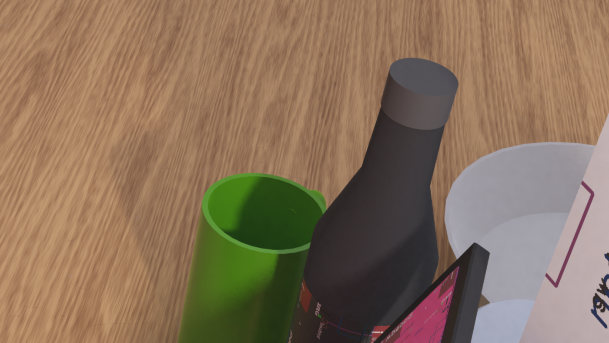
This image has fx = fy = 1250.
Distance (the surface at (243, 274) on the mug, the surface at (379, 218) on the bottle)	0.108 meters
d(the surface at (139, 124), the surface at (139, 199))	0.085 meters
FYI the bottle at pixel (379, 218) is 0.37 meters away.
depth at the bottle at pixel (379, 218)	0.37 meters
